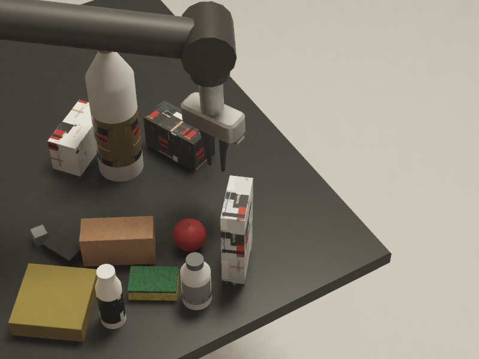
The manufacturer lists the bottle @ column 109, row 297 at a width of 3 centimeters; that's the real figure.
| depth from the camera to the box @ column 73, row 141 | 132 centimeters |
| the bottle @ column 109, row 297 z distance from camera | 112 centimeters |
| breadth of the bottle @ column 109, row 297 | 3 centimeters |
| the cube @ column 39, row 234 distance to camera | 125 centimeters |
